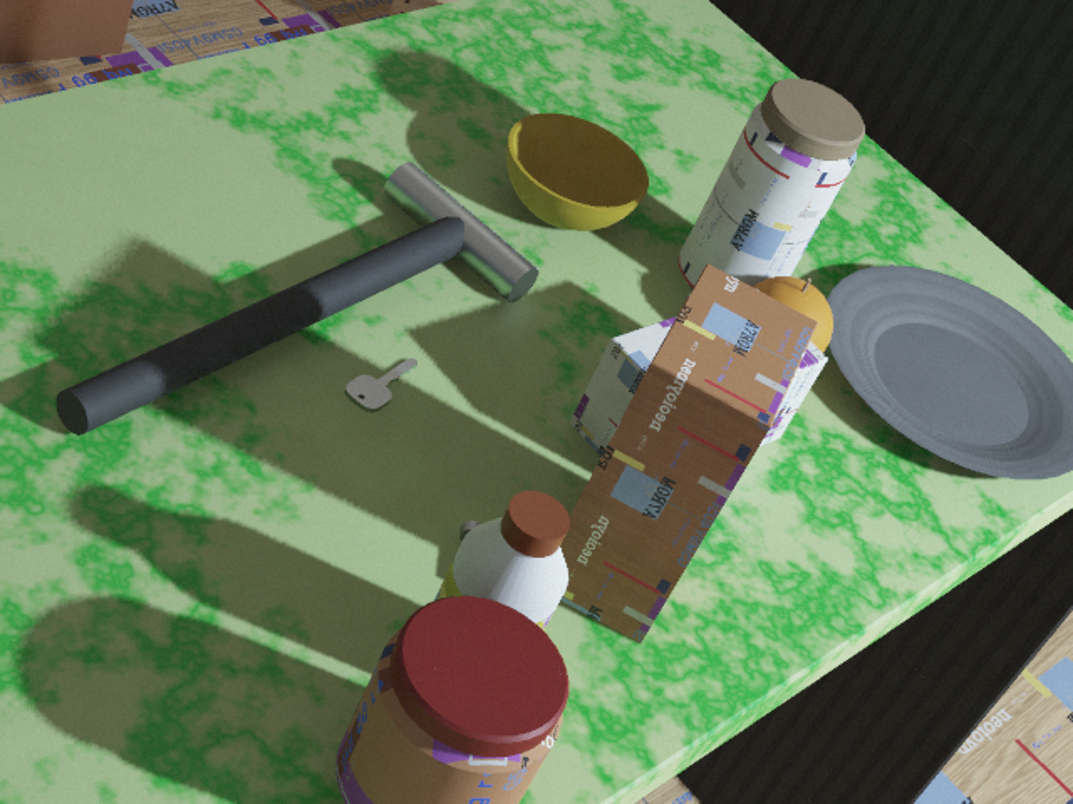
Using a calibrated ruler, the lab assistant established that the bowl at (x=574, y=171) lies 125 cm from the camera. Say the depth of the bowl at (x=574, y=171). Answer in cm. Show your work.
Distance from the camera = 125.0 cm (given)
There's nothing to calculate: the depth is 125.0 cm.
